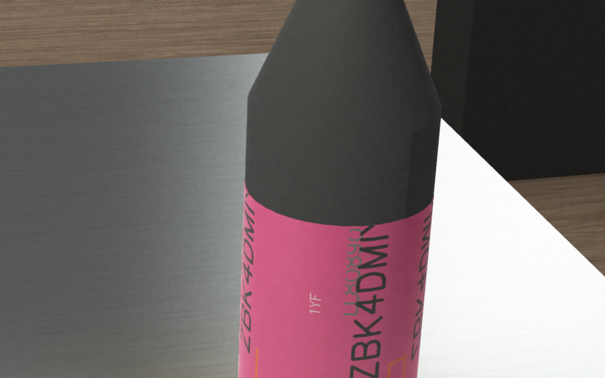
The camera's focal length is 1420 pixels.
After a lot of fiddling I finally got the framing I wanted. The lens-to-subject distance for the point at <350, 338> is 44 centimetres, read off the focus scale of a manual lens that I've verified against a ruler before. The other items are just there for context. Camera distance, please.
It's 44 centimetres, as stated.
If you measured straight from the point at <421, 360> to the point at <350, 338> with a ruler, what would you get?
15.2 centimetres
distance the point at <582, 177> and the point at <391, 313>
It comes to 184 centimetres.
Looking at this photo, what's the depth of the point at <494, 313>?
That's 62.5 centimetres.
